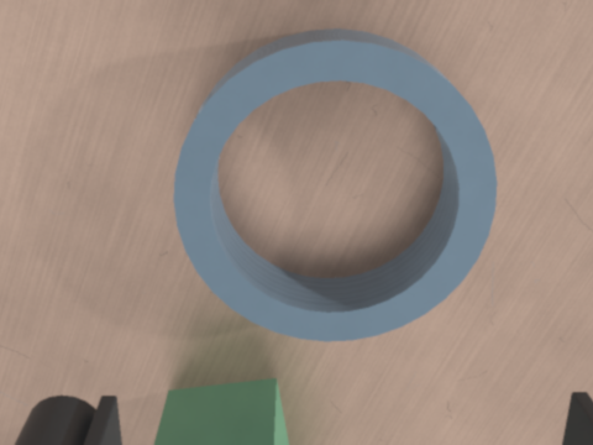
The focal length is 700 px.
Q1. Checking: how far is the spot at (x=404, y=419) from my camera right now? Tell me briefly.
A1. I'd estimate 27.6cm.

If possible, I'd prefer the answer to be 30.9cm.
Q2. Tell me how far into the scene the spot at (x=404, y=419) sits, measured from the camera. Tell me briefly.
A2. Estimated at 27.6cm.

